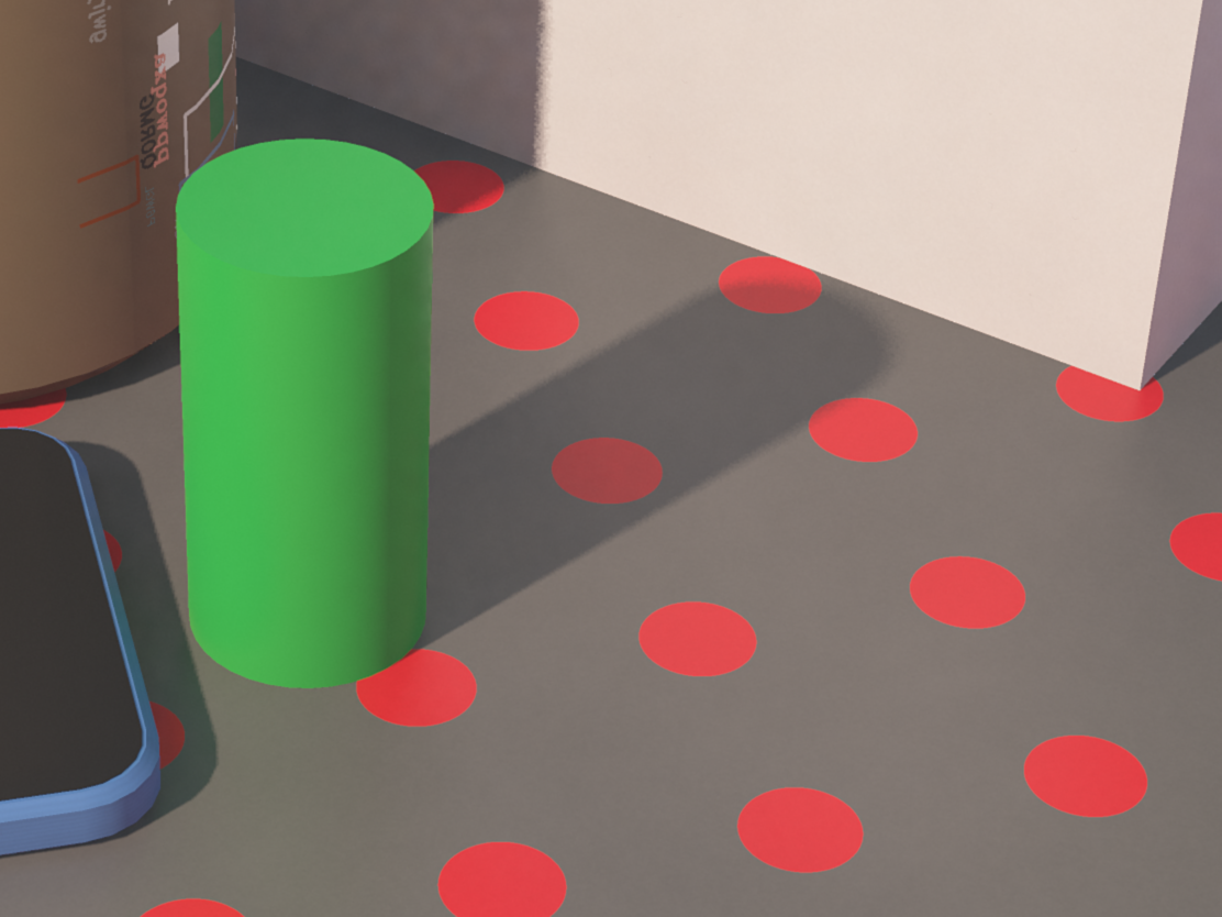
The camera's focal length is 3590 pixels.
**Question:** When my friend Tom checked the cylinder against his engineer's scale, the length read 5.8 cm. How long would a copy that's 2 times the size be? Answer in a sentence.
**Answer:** That comes to 11.6 cm.

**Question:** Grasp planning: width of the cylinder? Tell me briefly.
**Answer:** 2.5 cm

